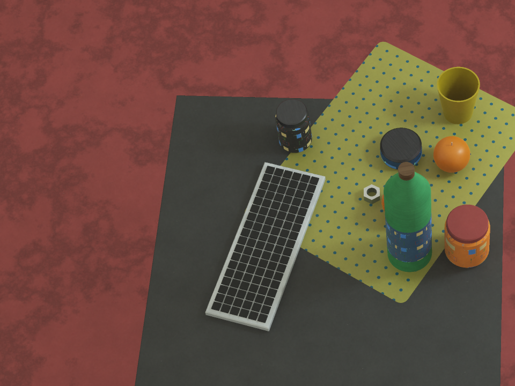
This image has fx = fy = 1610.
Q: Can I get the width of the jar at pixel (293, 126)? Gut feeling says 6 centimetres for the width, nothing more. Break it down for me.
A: Distance from the camera: about 323.5 cm
Edge pixels: (277, 128), (309, 123)
Span in the image = sqrt((309 - 277)^2 + (128 - 123)^2) = 32 px
True span = distance from the camera * span in the image / focal length = 323.5 * 32 / 1610 = 6.4 cm
